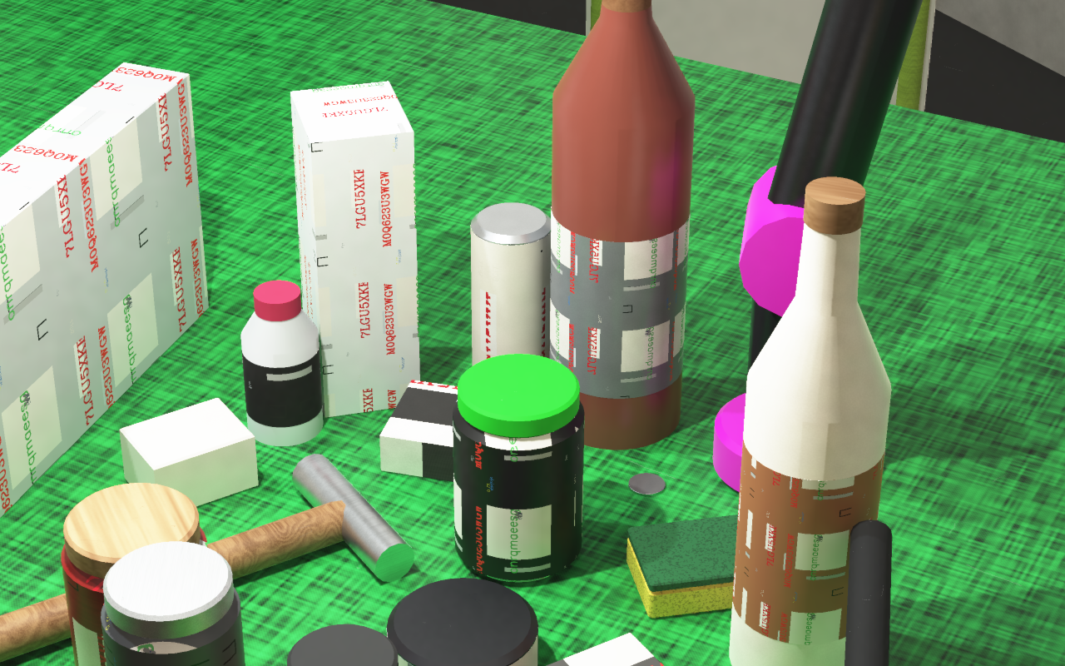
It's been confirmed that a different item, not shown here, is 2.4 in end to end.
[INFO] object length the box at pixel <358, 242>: 8.6 in.
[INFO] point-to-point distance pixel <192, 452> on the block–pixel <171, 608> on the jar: 11.9 in.
